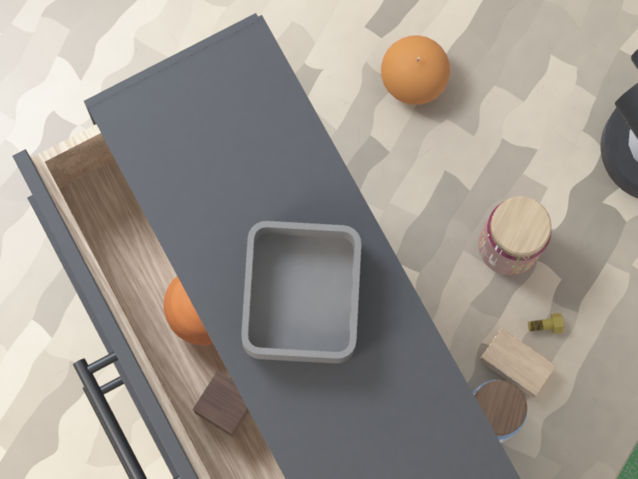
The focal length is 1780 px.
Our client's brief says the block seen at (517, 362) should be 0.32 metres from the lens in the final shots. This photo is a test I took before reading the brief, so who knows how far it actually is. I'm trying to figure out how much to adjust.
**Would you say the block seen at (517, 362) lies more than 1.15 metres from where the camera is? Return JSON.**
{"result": true}

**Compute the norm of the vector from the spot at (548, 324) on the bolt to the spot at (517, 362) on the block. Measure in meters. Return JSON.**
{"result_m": 0.06}

